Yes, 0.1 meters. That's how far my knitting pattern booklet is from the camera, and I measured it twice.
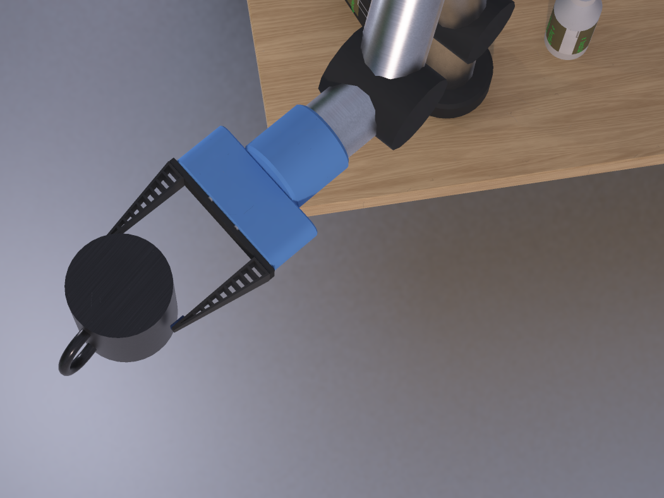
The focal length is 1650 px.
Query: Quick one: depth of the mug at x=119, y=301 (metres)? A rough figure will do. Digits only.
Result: 1.4
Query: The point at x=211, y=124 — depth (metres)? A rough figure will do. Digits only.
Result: 2.6
